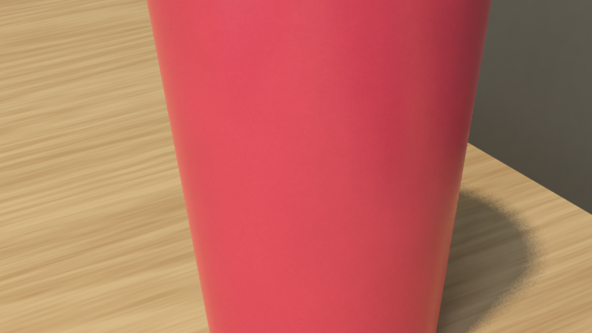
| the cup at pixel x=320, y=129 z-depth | 252 mm |
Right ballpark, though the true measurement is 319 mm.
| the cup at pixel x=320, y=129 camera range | 319 mm |
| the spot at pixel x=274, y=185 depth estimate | 330 mm |
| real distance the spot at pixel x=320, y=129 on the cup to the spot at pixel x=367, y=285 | 51 mm |
